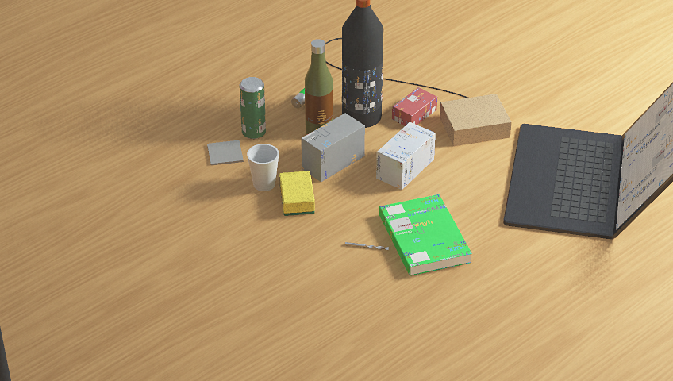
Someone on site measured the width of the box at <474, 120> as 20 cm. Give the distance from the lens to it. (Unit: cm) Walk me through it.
Physical size = 20.0 cm (from the question)
Edge pixels: (443, 124), (507, 115)
Size in the image = sqrt((507 - 443)^2 + (124 - 115)^2) = 65 px
Focal length ≈ 1540 px
Depth = focal length * physical size / size in the image = 1540 * 20.0 / 65 = 473.8 cm
